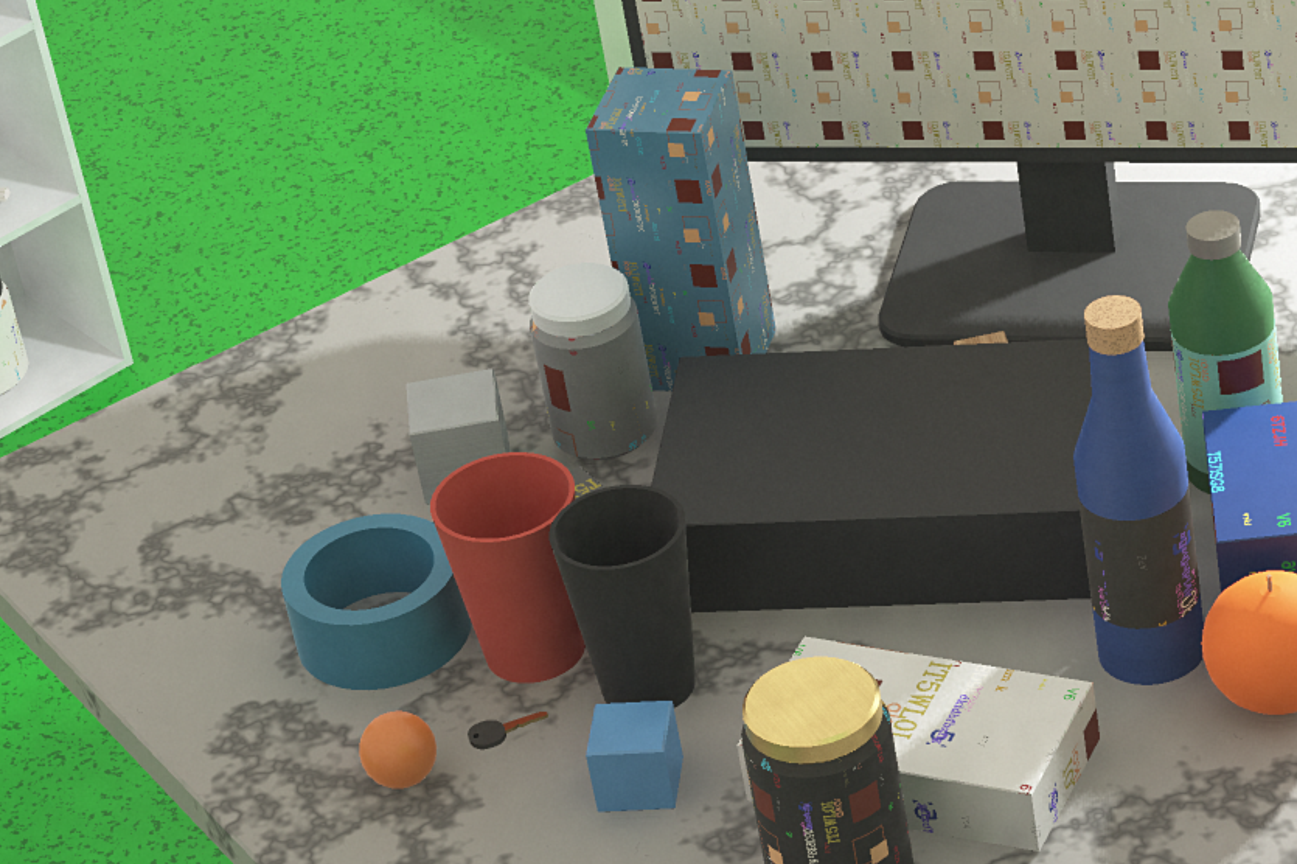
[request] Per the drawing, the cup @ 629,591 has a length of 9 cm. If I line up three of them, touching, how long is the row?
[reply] It works out to 27 cm.
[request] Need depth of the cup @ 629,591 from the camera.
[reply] The depth is 197 cm.
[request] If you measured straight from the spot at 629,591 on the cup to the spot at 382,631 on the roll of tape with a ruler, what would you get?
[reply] 13 cm
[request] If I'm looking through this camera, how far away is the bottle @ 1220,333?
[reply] Depth: 203 cm.
